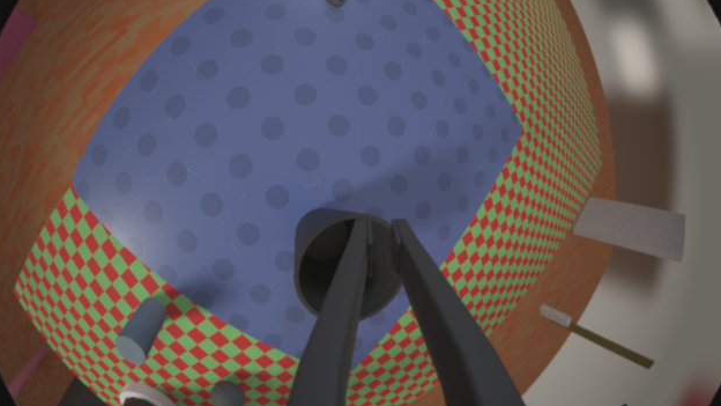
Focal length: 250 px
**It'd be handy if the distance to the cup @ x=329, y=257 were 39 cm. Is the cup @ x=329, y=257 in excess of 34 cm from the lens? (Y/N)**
N.

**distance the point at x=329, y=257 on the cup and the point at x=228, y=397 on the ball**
20.5 cm.

